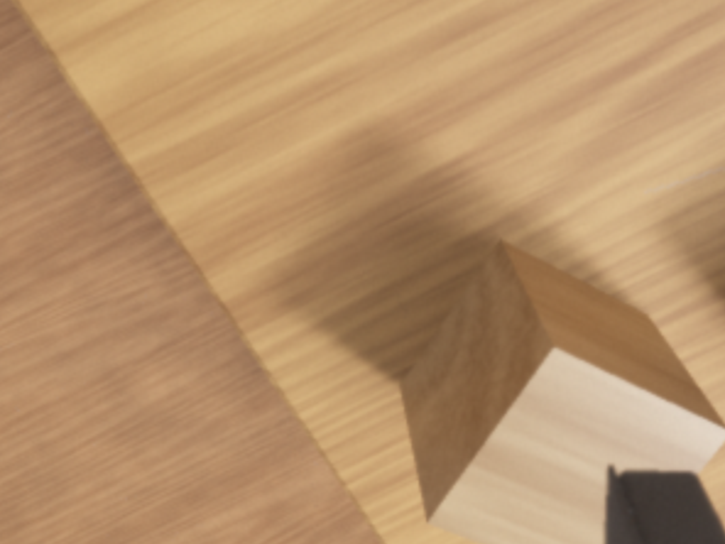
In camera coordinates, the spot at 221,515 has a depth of 106.1cm.
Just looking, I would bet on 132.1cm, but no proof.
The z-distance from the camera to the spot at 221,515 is 106.1cm.
